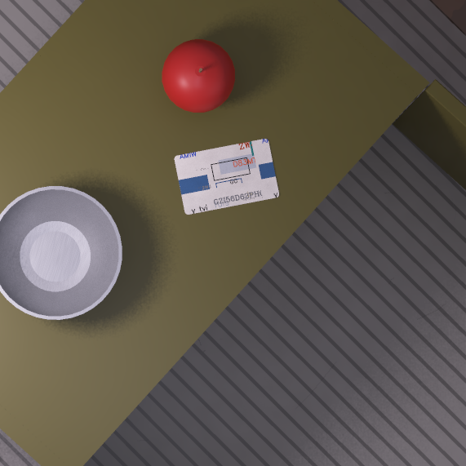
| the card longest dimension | 9 centimeters |
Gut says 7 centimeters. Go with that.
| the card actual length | 9 centimeters |
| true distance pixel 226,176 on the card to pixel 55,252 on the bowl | 17 centimeters |
